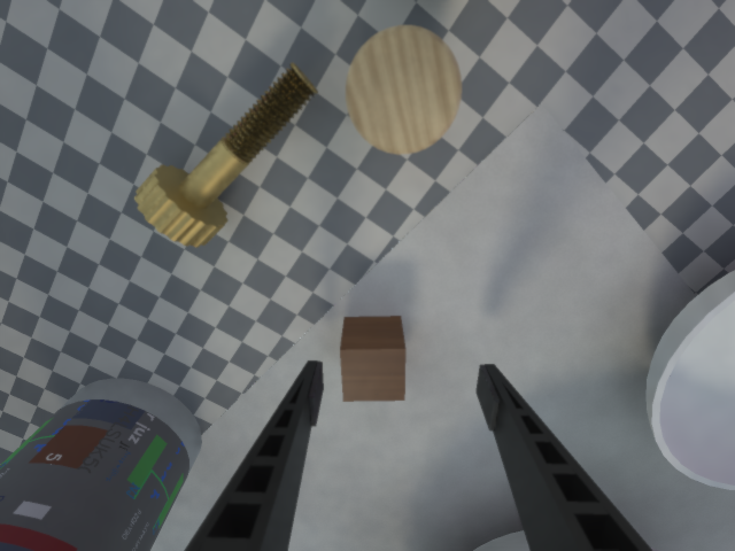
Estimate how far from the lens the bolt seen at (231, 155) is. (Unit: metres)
0.123m
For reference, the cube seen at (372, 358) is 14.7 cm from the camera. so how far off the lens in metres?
0.147m
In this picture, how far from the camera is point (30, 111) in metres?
0.137m
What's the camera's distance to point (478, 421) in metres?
0.193m
